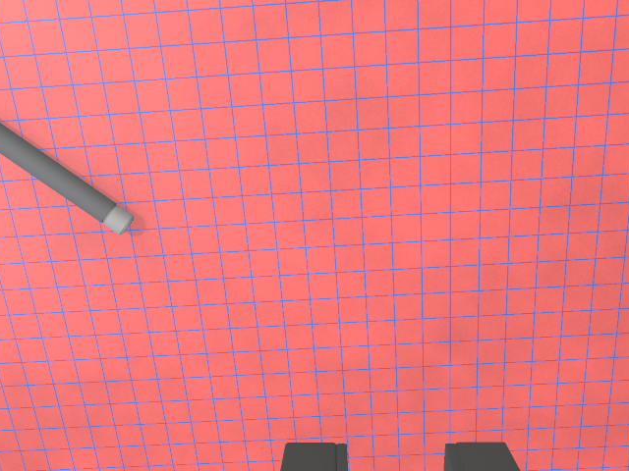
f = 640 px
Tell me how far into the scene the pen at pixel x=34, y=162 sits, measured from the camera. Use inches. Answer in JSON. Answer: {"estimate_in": 10.3}
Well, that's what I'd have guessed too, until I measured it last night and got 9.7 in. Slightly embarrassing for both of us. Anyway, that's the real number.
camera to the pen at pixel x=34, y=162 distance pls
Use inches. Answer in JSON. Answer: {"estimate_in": 9.7}
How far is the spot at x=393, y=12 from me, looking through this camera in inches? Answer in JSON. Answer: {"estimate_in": 9.1}
